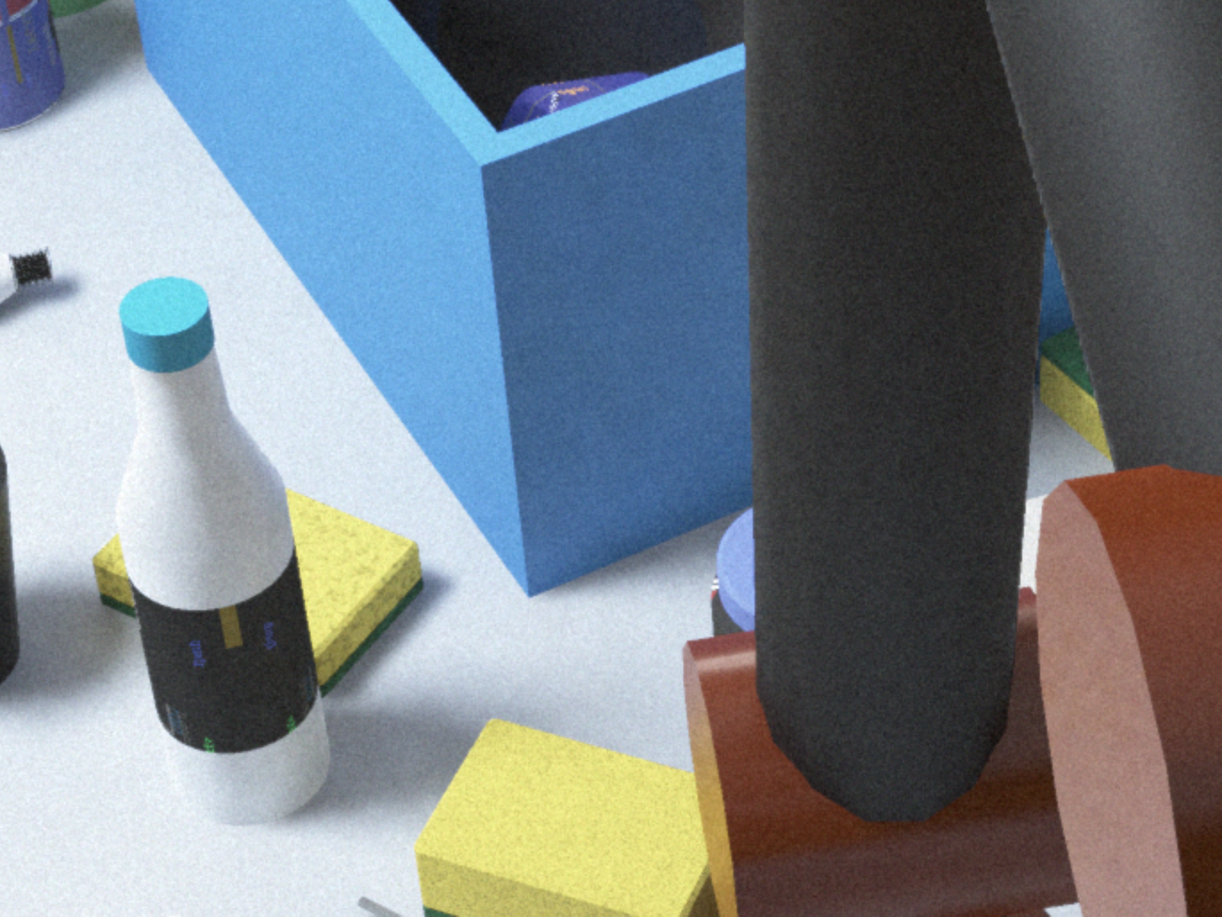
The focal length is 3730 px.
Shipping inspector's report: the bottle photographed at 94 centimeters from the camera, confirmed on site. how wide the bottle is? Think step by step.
Depth = 94.0 cm (from the question)
Endpoints: (127, 567), (293, 534)
Size in pixels = √((293 − 127)² + (567 − 534)²) = 169 px
Physical size = depth × size in pixels ÷ focal length = 94.0 × 169 ÷ 3730 = 4.3 cm
